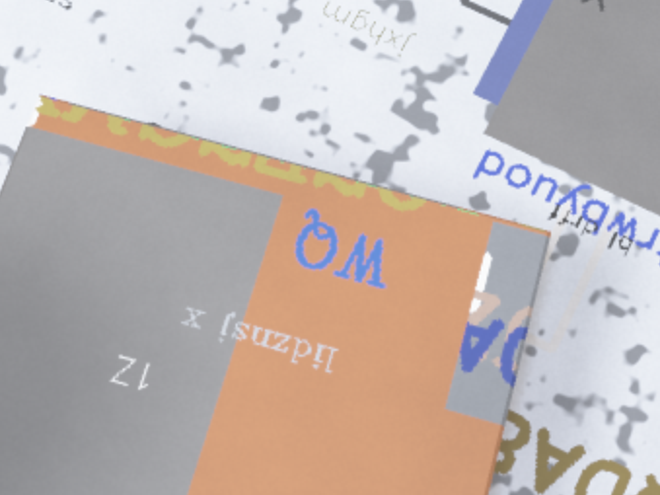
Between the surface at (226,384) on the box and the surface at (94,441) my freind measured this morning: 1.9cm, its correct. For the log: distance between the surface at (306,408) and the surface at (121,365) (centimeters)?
2.6cm
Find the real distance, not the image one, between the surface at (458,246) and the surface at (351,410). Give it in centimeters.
It comes to 2.8cm.
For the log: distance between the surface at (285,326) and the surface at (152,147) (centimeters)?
I get 3.3cm.
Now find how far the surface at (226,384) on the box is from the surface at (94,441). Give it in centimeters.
It's 1.9cm.
